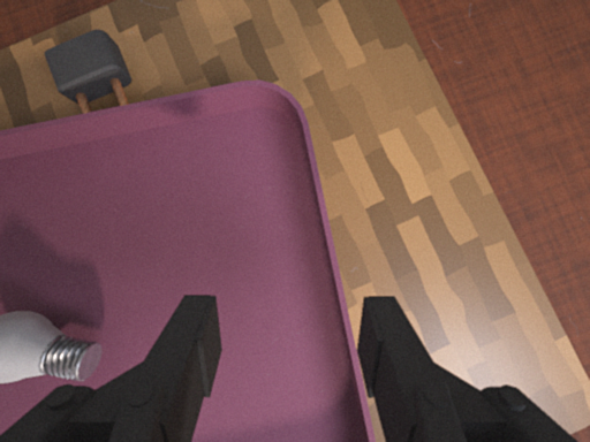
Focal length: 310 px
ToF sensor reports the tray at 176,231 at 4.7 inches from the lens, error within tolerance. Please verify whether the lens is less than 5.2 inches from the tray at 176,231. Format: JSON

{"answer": true}

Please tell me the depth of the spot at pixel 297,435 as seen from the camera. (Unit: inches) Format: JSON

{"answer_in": 4.4}

